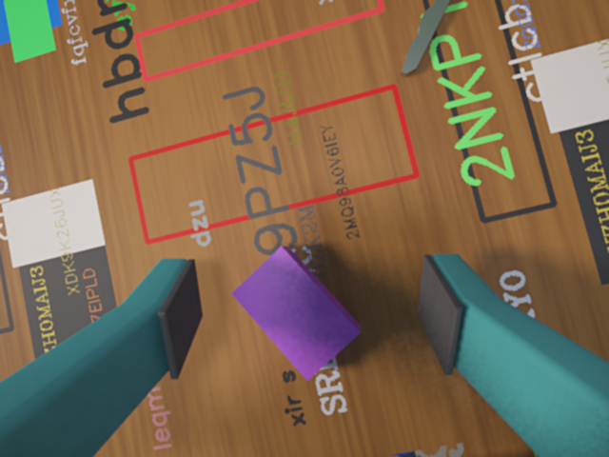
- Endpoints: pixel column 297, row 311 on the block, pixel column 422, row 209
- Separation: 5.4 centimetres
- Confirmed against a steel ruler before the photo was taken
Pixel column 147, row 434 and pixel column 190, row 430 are 1.7 centimetres apart.
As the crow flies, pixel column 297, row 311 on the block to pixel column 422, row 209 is 5.4 centimetres.
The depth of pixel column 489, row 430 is 13 centimetres.
